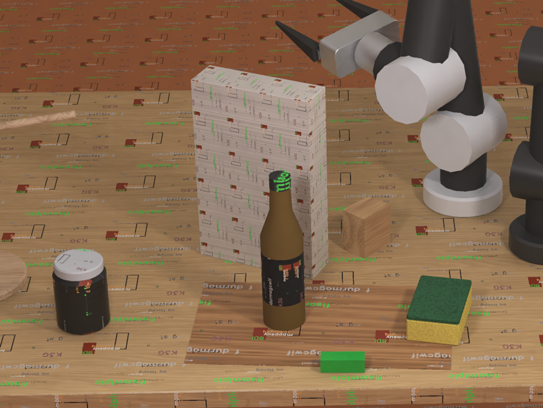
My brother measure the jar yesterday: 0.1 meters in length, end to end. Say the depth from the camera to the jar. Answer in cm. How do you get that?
Actual span = 10.0 cm (given)
Edge pixels: (77, 249), (84, 334)
Apparent span = √((84 − 77)² + (334 − 249)²) = 85 px
Focal length ≈ 1860 px
Distance from the camera = focal length × actual span / apparent span = 1860 × 10.0 / 85 = 218.8 cm
